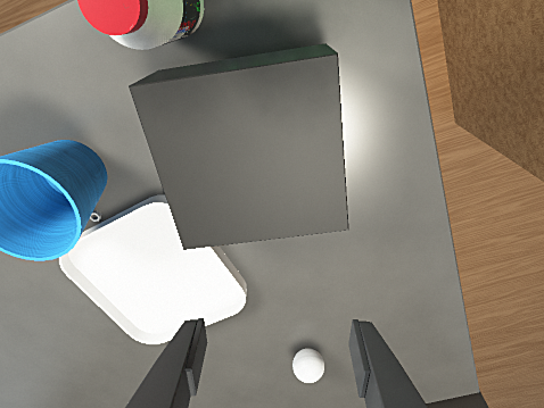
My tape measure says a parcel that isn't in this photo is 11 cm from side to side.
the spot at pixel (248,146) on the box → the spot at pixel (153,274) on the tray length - 22.1 cm
